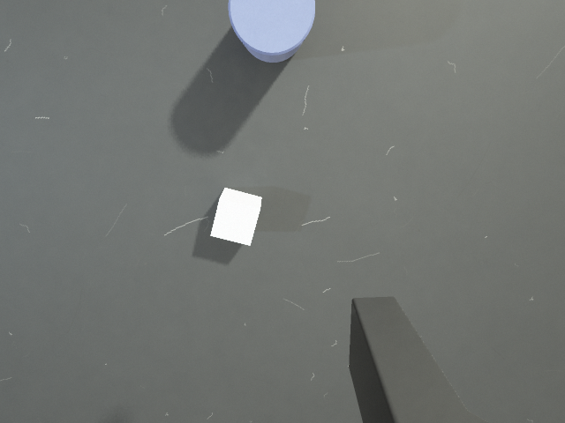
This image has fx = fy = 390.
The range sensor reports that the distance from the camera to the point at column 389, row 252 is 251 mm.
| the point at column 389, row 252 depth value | 251 mm. |
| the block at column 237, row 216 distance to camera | 217 mm. |
